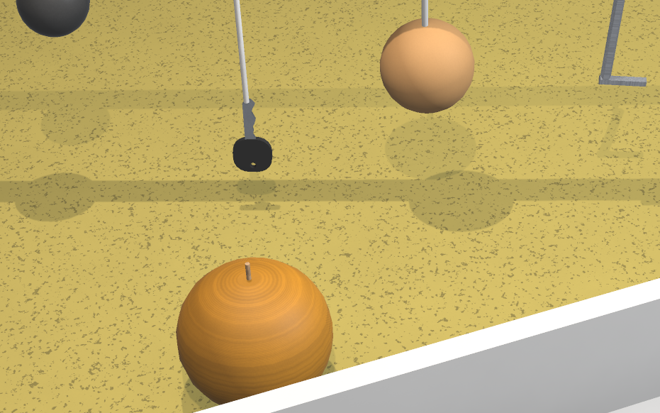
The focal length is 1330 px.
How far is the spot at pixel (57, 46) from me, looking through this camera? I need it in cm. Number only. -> 106
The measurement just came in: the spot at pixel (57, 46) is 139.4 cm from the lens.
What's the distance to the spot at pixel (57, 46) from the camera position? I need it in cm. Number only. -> 139.4
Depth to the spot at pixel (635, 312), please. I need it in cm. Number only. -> 88.1
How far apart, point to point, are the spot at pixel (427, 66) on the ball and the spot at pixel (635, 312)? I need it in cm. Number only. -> 25.5
